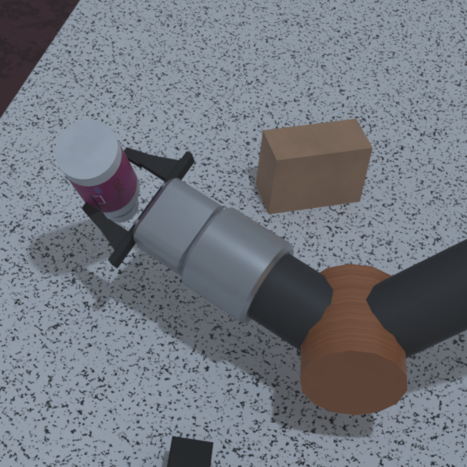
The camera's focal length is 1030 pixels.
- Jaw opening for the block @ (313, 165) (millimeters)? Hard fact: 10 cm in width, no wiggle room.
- 100 millimeters
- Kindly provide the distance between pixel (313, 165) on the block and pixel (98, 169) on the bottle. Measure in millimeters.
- approximately 240 millimeters
